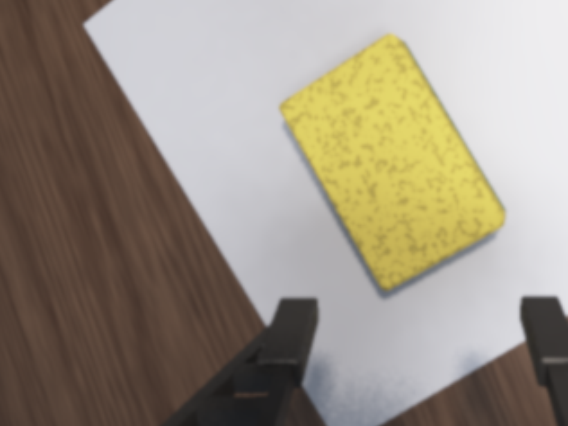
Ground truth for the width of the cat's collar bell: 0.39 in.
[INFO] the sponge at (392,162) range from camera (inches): 10.2
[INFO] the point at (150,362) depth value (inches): 14.3
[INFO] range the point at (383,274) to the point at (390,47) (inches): 4.1
